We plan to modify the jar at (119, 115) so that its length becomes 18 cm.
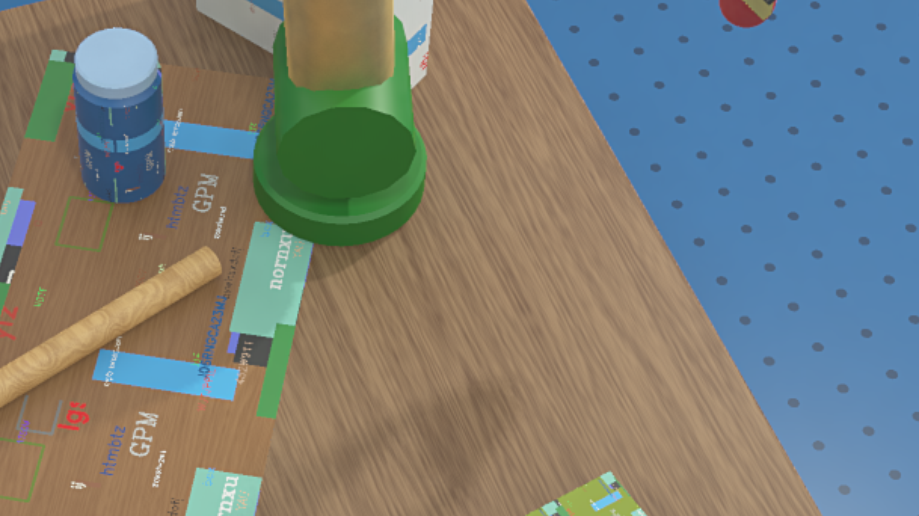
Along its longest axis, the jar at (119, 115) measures 14 cm.
